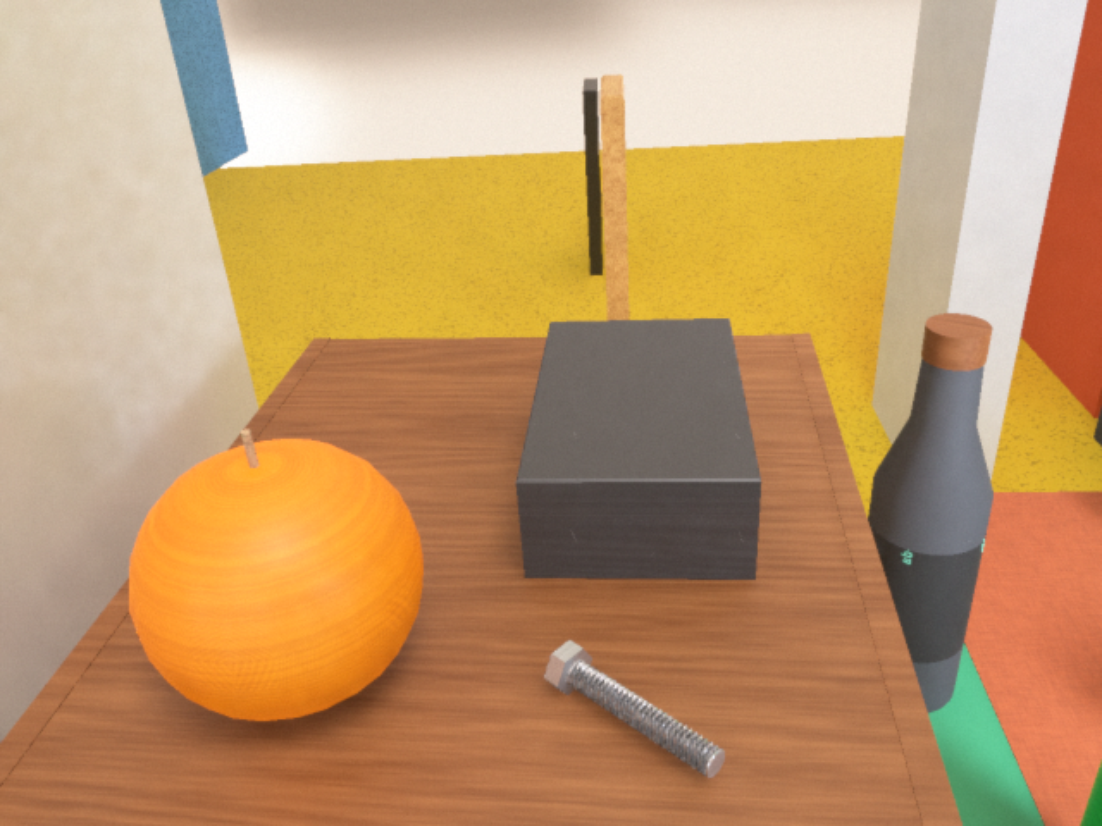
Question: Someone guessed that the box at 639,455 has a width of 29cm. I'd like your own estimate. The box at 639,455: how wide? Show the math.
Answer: Depth ≈ 29.9 cm
Endpoints: (524, 449), (753, 449)
Size in the image = 753 − 524 = 229 px
Focal length ≈ 940 px
Real size = depth × size in the image ÷ focal length = 29.9 × 229 ÷ 940 = 7.3 cm
